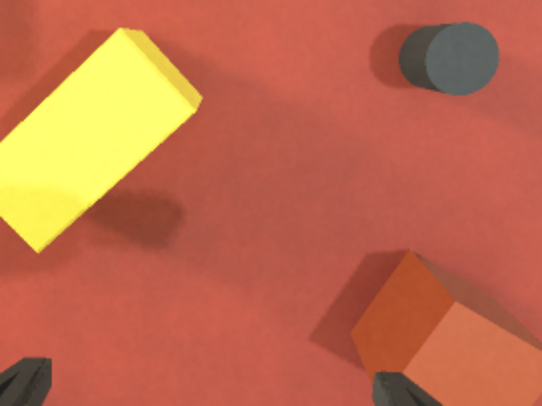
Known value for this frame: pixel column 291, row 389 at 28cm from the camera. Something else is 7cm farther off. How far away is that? Going by the figure you gave, it's 35cm.
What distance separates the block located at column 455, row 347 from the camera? 22cm from the camera.
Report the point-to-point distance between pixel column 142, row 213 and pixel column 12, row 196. It comes to 7cm.
